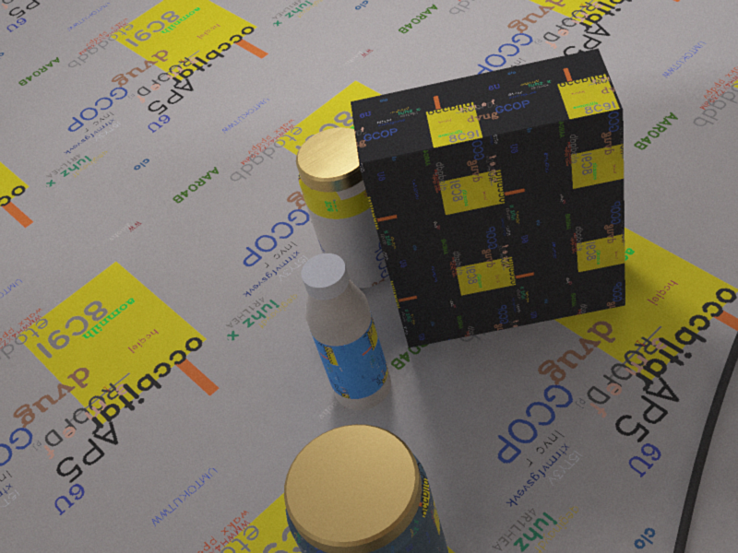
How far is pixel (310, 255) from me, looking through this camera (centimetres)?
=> roughly 90.3cm
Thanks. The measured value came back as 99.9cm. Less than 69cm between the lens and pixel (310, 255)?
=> no
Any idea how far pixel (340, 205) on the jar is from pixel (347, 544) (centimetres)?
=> roughly 31.2cm
